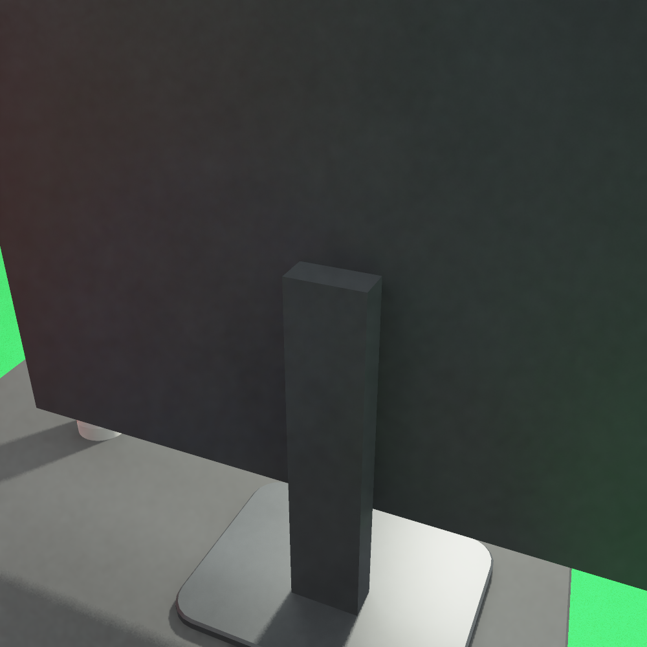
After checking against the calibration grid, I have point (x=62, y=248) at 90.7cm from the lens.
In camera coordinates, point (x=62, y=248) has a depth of 90.7cm.
